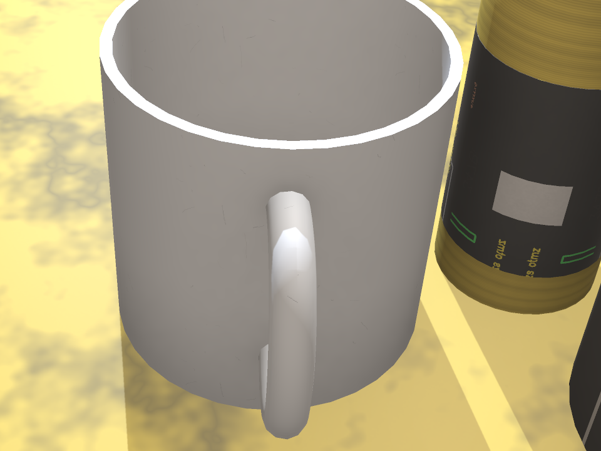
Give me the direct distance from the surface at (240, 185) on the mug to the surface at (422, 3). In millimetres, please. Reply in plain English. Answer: The distance from the surface at (240, 185) on the mug to the surface at (422, 3) is 81 mm.
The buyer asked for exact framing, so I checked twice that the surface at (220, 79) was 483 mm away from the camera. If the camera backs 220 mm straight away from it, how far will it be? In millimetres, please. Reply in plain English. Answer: Going by the figure you gave, it's 703 mm.
